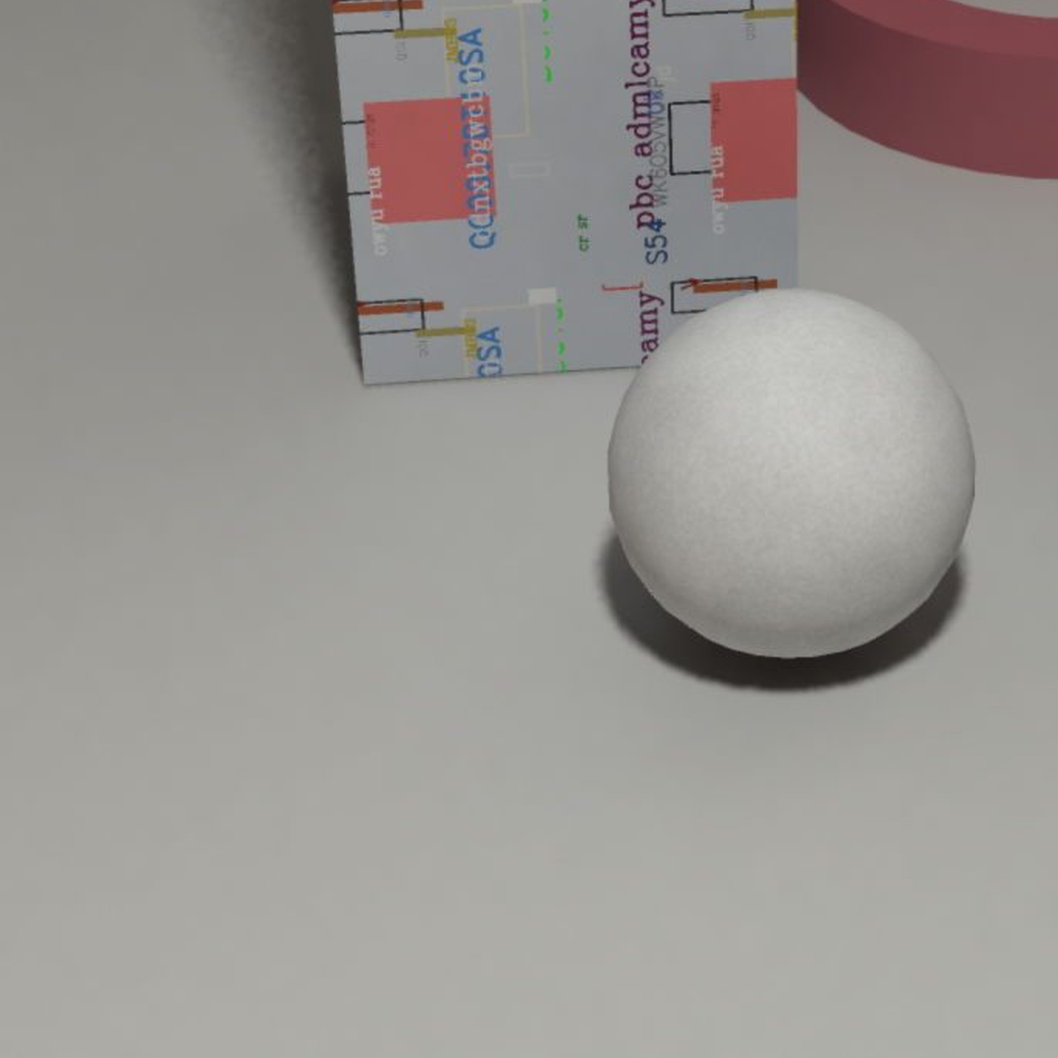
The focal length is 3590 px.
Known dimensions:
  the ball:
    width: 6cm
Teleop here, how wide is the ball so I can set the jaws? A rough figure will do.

Edge to edge, the ball spans 6cm.

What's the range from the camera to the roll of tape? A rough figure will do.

The camera is separated from the roll of tape by 74cm.

